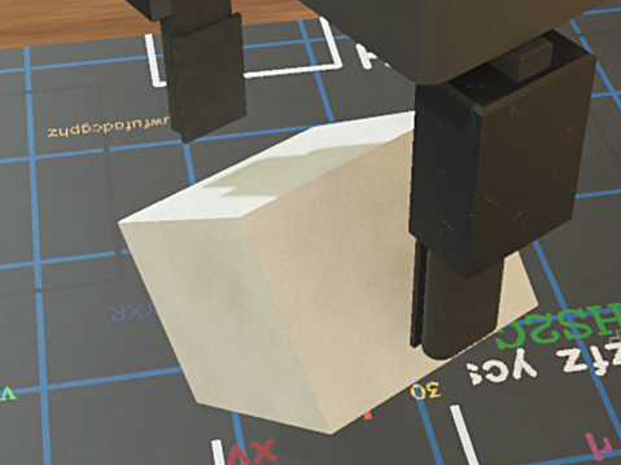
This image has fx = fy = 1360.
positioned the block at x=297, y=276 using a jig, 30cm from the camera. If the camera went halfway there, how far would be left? 15cm
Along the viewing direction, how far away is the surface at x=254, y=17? 96.3cm
